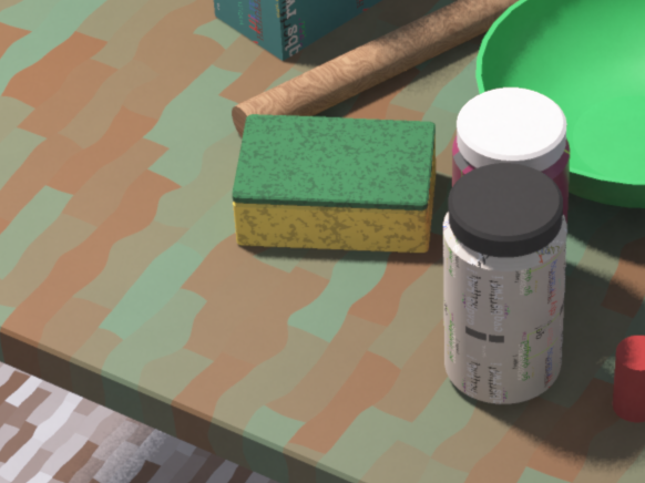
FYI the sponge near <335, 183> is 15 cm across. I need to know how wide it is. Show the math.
True size = 15.0 cm (as stated)
No estimate is needed, so the answer is 15.0 cm.
